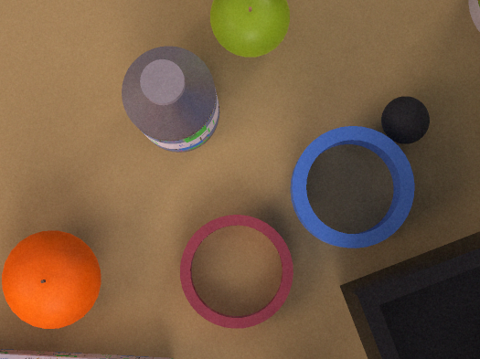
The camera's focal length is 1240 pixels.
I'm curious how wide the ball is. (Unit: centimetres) Maybe 3.9 centimeters.
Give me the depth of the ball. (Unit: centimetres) The depth is 101.4 centimeters.
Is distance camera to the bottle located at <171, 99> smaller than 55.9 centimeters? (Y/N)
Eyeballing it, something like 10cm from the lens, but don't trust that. N.
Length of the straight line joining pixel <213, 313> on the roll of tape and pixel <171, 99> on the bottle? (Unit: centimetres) Estimated: 24.7 centimeters.
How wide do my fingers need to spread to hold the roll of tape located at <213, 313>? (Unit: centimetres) I'd put it at 9.2 centimeters.
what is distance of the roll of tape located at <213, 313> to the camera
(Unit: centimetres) Maybe 101.8 centimeters.
